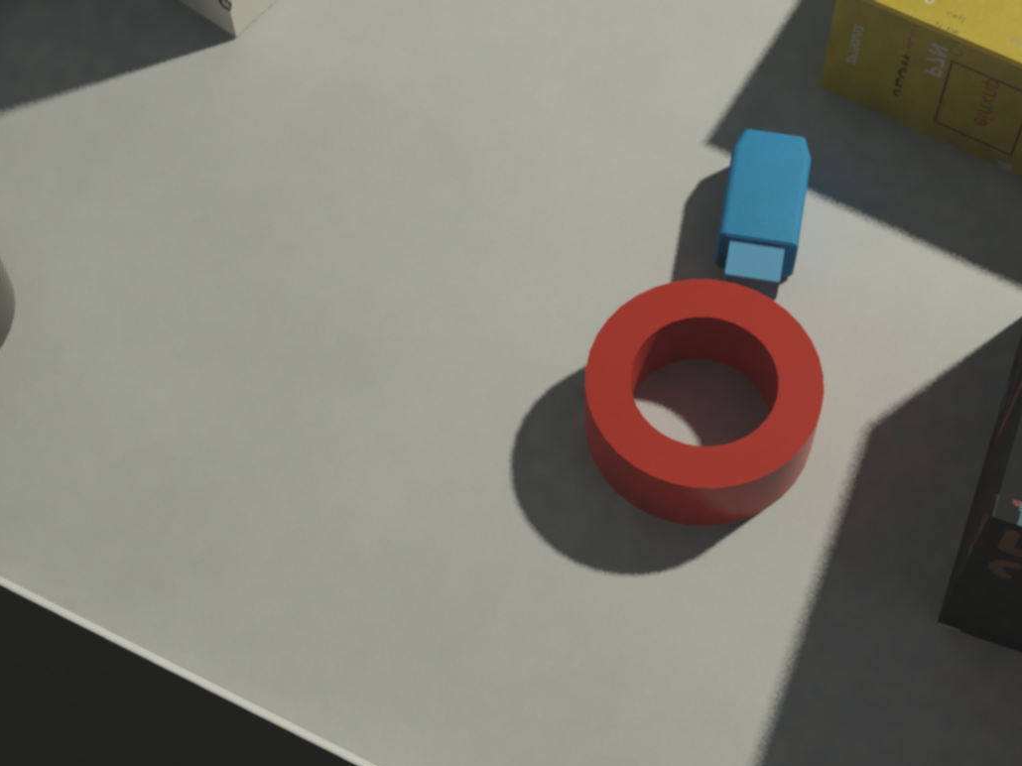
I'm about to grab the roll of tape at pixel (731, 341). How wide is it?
Just about 51 mm.
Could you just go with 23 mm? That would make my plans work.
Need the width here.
Something like 51 mm.
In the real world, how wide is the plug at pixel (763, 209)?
Somewhere near 18 mm.
